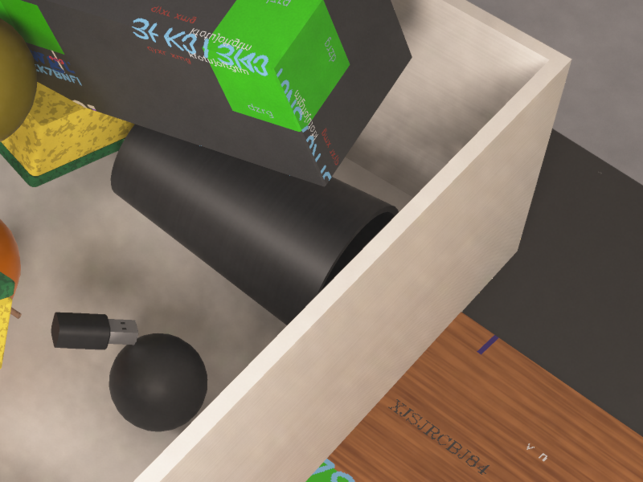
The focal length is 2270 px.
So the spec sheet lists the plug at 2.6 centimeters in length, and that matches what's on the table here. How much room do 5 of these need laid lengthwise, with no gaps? 13 centimeters.
